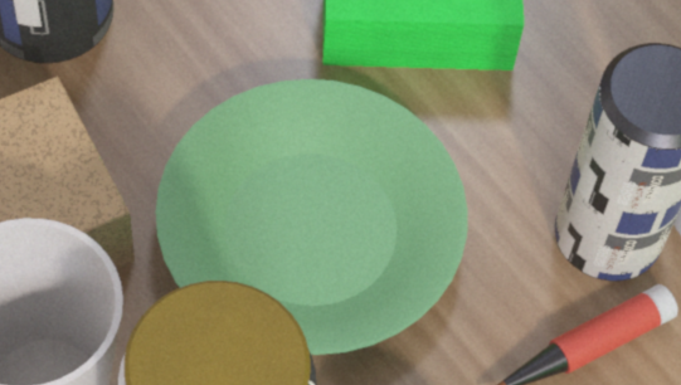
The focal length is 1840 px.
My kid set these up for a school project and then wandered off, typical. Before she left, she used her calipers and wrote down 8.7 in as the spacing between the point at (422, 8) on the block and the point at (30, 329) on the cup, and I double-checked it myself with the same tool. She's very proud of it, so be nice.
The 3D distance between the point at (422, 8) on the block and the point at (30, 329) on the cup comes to 8.7 in.
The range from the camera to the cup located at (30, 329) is 29.7 in.
